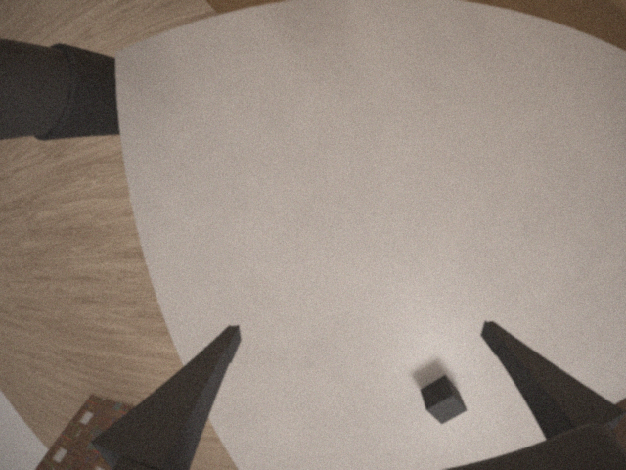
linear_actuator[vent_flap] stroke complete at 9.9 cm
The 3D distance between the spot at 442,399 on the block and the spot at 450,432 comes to 12 cm.
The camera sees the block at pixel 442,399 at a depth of 22 cm.
